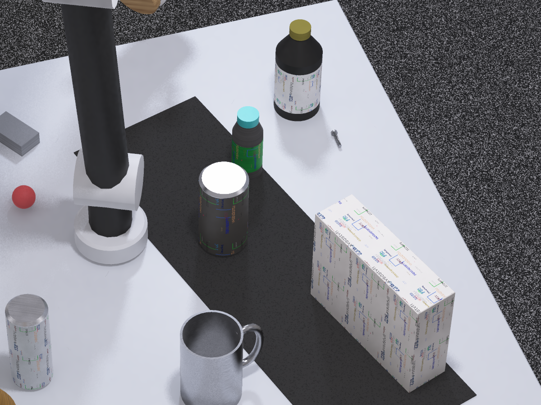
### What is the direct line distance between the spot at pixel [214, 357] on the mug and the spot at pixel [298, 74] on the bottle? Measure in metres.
roughly 0.53 m

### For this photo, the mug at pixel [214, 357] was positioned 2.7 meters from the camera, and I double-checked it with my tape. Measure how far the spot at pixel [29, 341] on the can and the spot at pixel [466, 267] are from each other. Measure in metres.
I get 0.62 m.

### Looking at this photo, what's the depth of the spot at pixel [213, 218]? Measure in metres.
It's 2.91 m away.

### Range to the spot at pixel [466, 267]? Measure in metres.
2.97 m from the camera.

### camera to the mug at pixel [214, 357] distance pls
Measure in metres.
You said it's 2.7 m.

